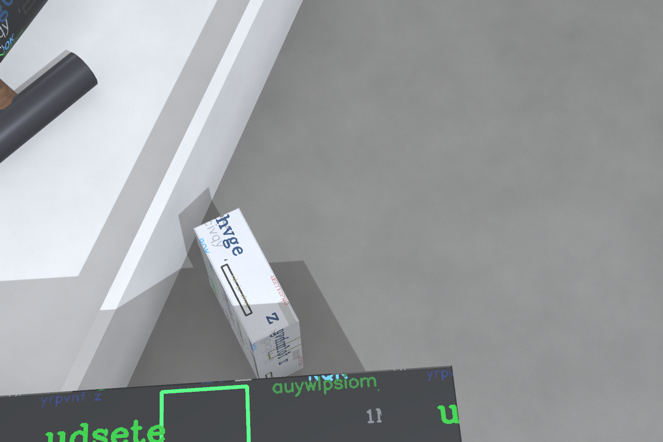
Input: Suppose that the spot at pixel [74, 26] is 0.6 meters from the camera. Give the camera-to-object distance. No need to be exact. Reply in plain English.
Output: The distance between the lens and the spot at pixel [74, 26] is 0.6 meters.
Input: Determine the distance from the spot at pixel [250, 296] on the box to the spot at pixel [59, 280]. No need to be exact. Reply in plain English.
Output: As the crow flies, the spot at pixel [250, 296] on the box to the spot at pixel [59, 280] is 0.14 meters.
